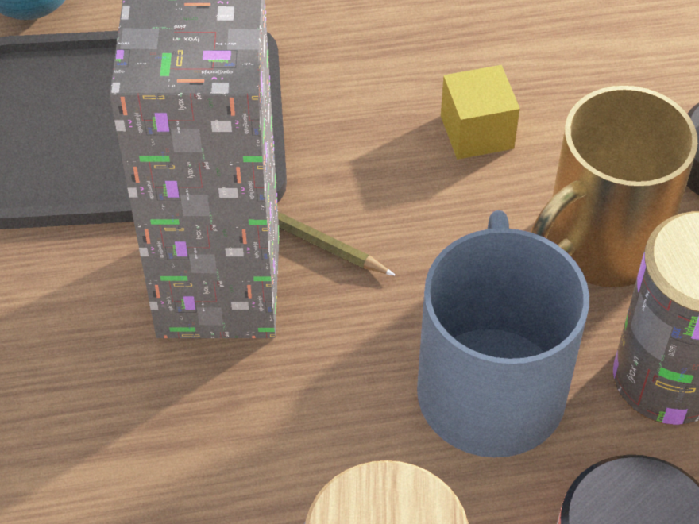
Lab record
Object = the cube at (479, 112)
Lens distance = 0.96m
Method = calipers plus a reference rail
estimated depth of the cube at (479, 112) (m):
0.96
